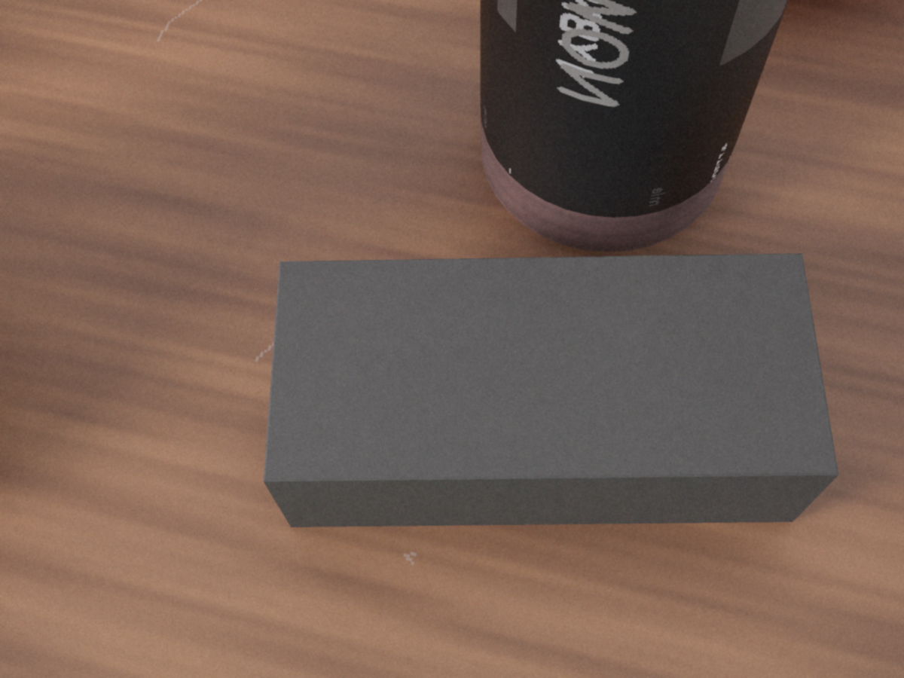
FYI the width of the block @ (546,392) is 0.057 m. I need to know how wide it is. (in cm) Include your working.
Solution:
True span ≈ 5.7 cm (from the question)
Answer: 5.7 cm
